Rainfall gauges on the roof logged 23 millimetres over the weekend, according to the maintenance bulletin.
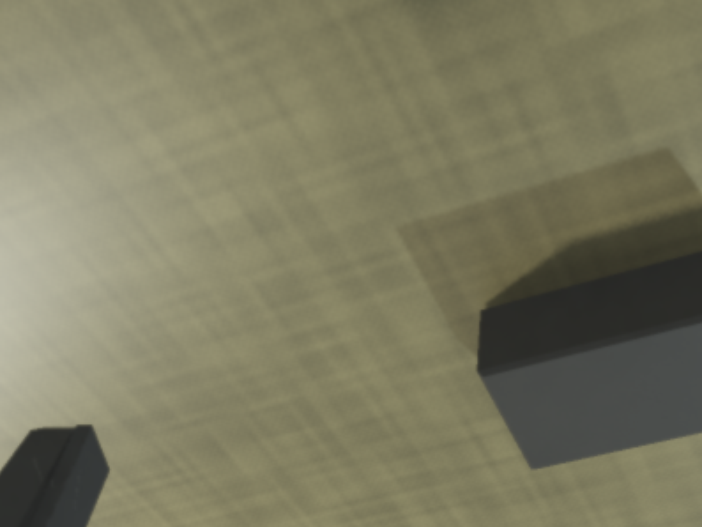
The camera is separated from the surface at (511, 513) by 227 millimetres.
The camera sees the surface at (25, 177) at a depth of 181 millimetres.
